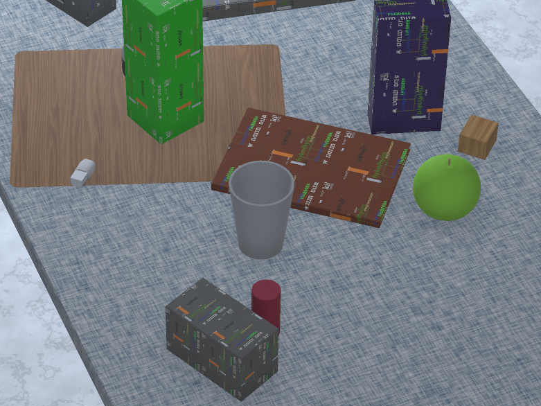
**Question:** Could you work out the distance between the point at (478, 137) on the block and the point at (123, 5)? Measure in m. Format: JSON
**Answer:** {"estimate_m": 0.47}

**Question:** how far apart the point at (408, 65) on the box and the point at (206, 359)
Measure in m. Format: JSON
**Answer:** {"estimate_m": 0.49}

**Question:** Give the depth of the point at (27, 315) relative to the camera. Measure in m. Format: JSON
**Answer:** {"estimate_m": 3.34}

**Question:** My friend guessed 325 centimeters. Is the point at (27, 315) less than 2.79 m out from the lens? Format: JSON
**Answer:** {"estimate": false}

